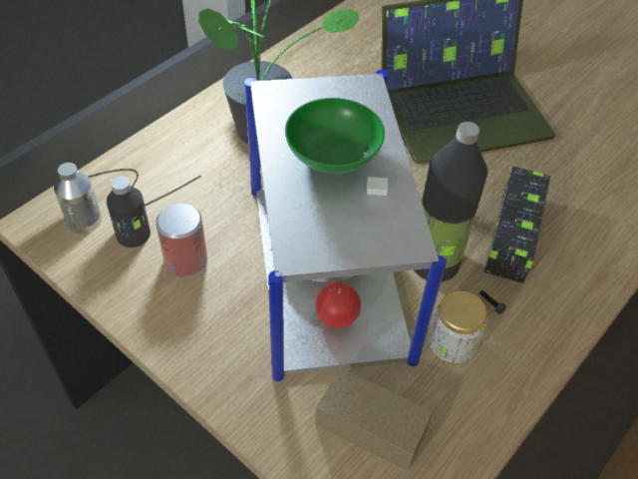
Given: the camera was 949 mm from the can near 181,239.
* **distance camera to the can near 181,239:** 949 mm
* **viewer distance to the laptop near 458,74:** 1273 mm
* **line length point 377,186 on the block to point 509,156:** 436 mm
